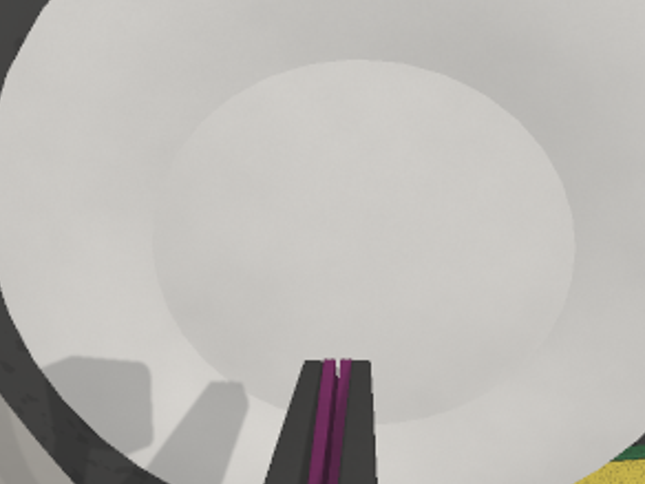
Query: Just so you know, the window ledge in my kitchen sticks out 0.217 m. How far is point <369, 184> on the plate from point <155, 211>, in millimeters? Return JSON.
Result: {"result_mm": 56}
